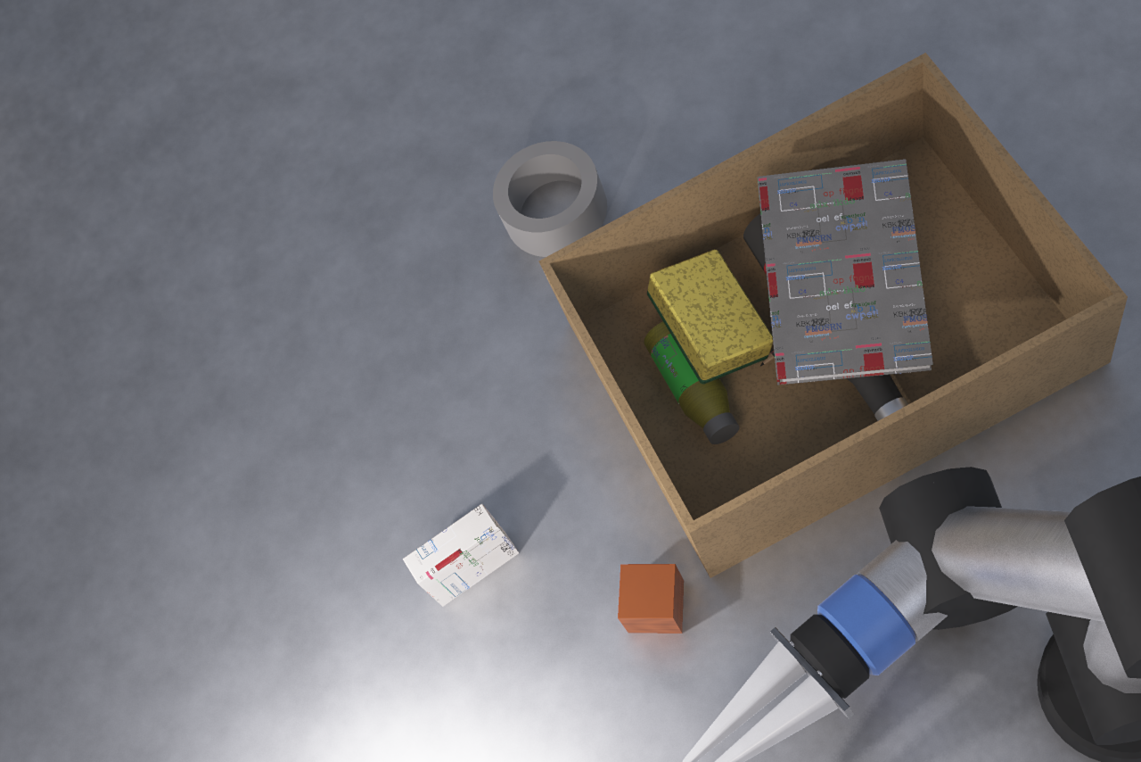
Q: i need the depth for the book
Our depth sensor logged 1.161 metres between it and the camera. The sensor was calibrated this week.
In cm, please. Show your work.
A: Distance ≈ 116.1 cm (your figure)
No estimate is needed, so the answer is 116.1 cm.
